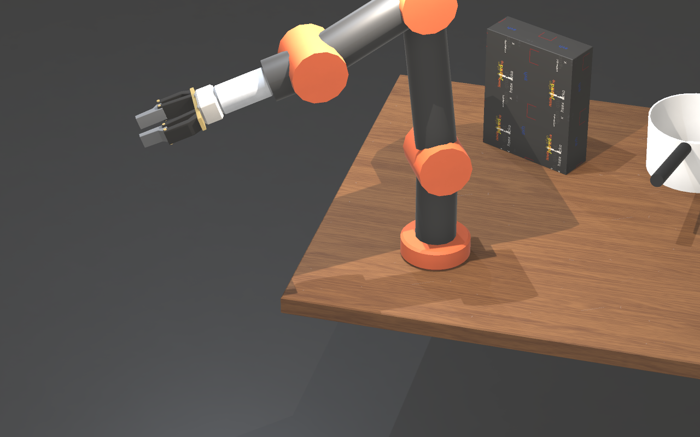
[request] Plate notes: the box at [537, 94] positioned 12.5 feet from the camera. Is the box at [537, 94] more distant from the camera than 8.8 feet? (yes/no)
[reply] Yes
